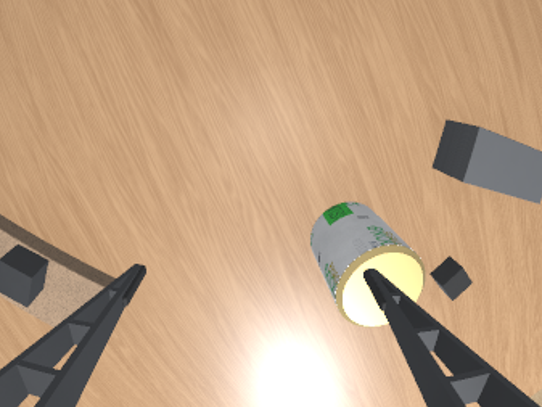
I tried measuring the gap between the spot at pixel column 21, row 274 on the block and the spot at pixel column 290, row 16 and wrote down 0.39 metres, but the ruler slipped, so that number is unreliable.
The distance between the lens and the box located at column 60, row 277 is 0.33 metres.
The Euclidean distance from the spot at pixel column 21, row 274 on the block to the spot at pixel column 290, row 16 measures 0.34 metres.
